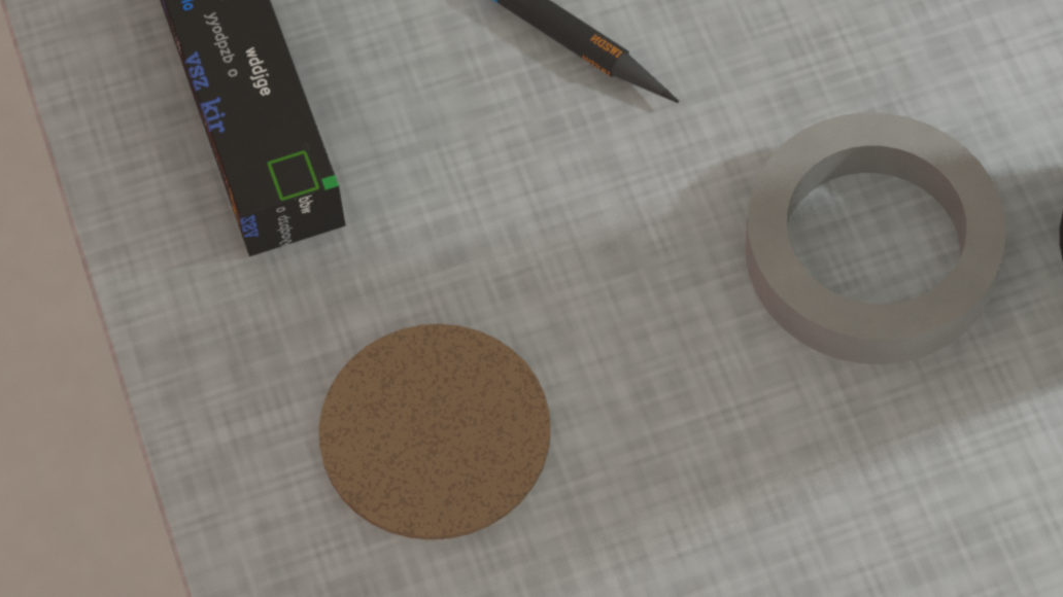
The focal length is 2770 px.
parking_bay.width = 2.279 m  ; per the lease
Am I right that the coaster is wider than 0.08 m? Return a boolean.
true

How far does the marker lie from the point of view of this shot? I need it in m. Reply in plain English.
In camera coordinates, the marker has a depth of 1.229 m.

